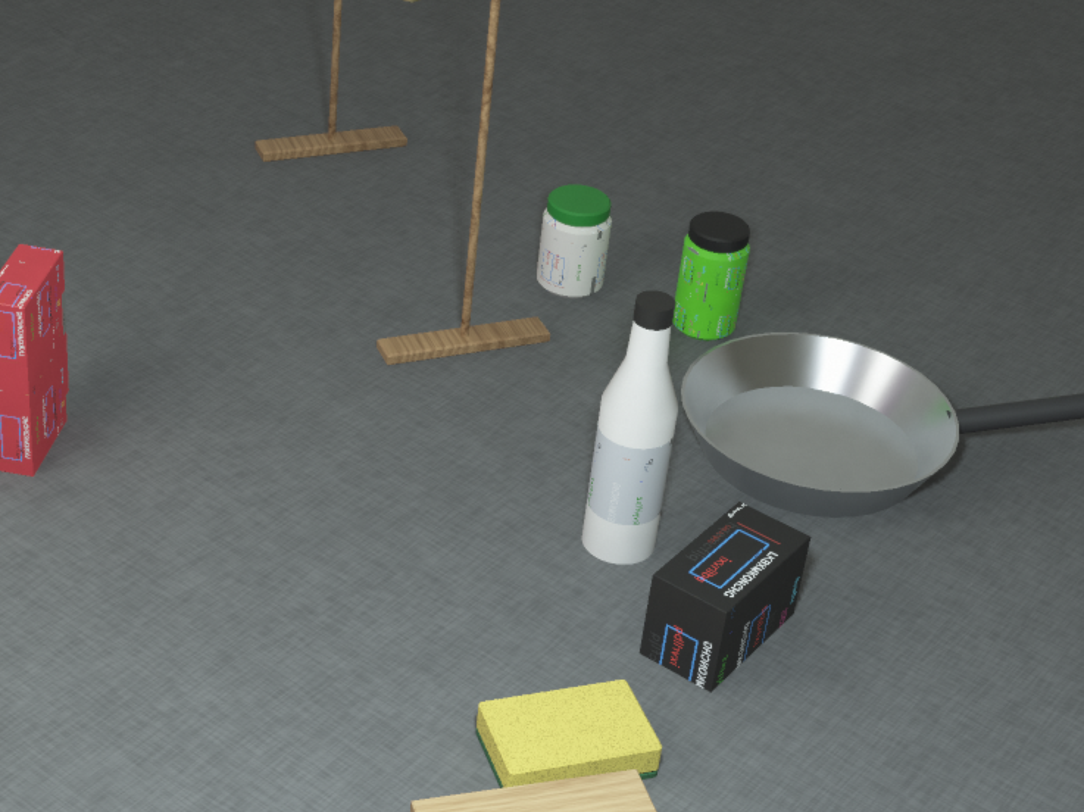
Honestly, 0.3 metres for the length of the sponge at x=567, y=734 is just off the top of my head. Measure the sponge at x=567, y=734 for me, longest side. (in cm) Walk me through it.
Depth ≈ 146.9 cm
Endpoints: (479, 739), (652, 728)
Span in the image = √((652 − 479)² + (739 − 728)²) = 173 px
Focal length ≈ 2070 px
Real span = depth × span in the image / focal length = 146.9 × 173 / 2070 = 12.3 cm
